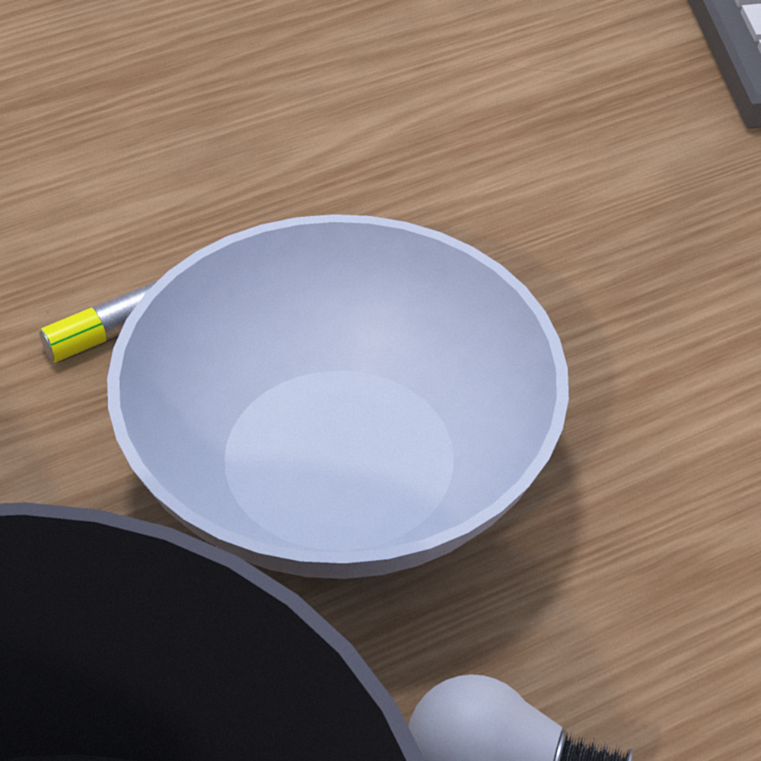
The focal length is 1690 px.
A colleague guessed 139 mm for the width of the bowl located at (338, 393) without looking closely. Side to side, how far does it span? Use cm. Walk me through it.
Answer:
Depth ~ 42.4 cm
Opposite edges: (108, 396), (568, 396)
Size in the image = 568 - 108 = 460 px
Real size = depth * size in the image / focal length = 42.4 * 460 / 1690 = 11.5 cm
